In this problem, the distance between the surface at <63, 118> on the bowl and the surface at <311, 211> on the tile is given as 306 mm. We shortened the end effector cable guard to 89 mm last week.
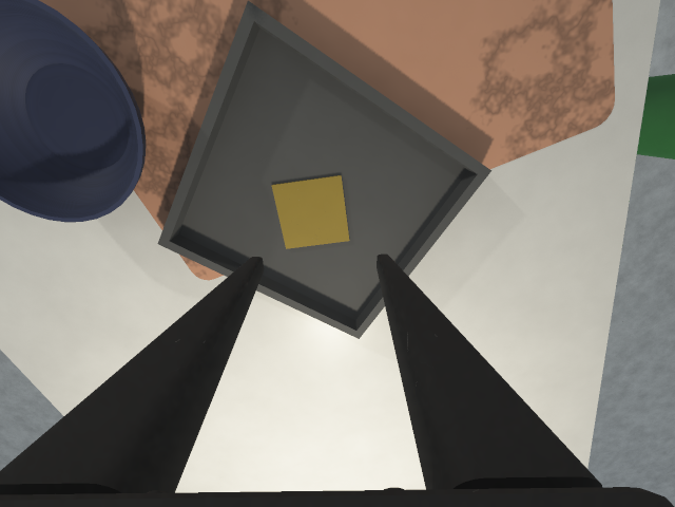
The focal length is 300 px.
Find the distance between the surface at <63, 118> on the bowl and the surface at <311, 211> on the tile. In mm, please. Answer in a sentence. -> The answer is 306 mm.
